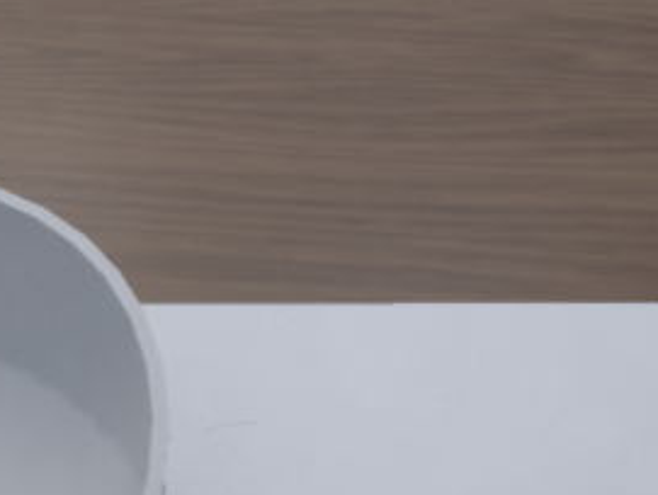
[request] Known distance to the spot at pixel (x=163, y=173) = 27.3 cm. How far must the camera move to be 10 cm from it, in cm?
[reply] 17.3 cm
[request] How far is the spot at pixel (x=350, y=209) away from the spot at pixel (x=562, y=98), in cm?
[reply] 7.5 cm
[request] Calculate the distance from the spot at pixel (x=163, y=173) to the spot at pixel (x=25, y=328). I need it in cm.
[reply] 7.7 cm
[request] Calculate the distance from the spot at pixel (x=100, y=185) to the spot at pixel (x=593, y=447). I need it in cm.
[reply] 14 cm
